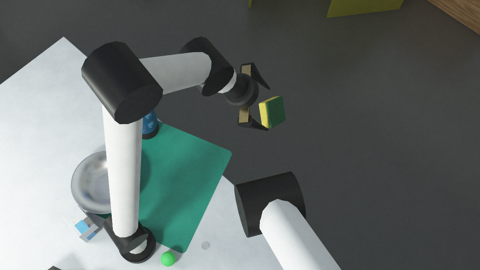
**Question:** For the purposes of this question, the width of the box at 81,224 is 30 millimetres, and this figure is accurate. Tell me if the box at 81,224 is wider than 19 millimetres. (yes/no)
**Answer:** yes

